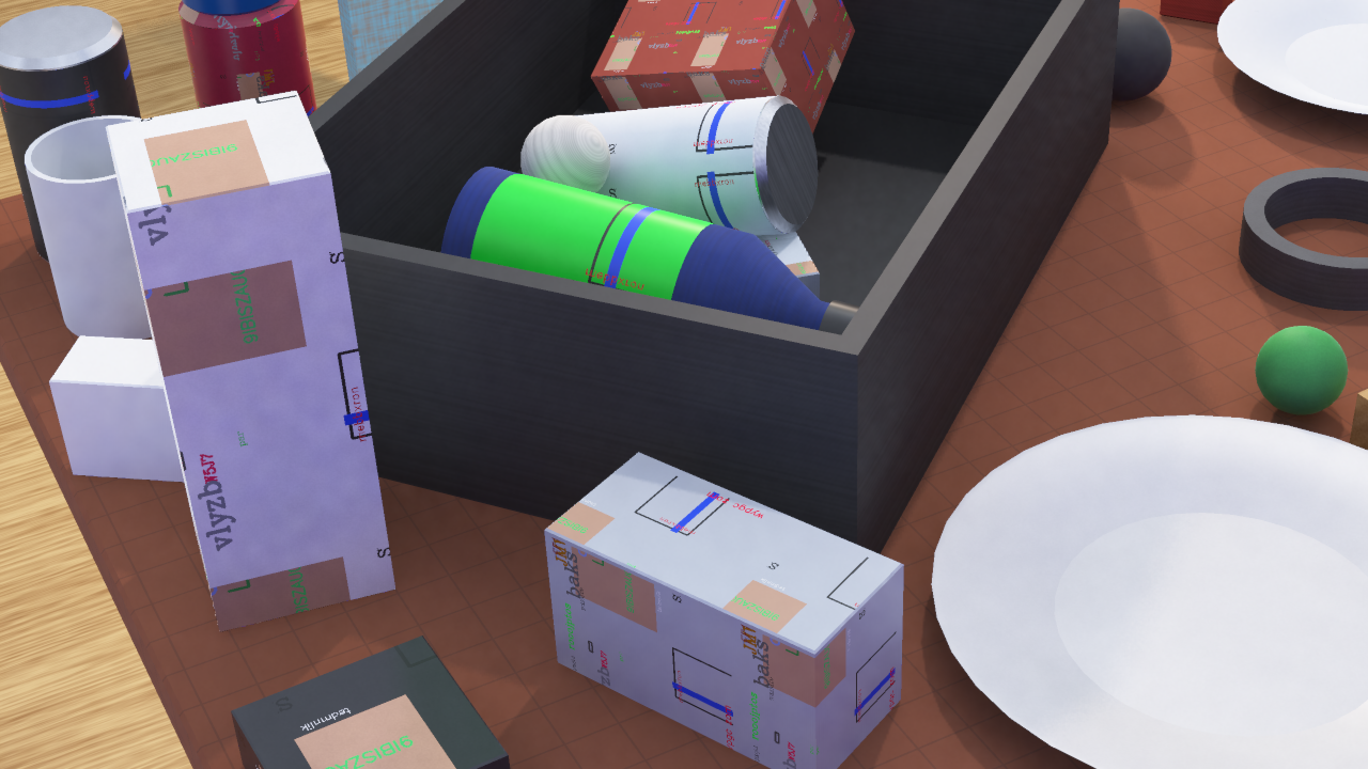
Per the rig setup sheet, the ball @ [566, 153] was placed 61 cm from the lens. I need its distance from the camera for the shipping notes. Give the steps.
Depth = 61.0 cm (as stated)
No estimate is needed, so the answer is 61.0 cm.
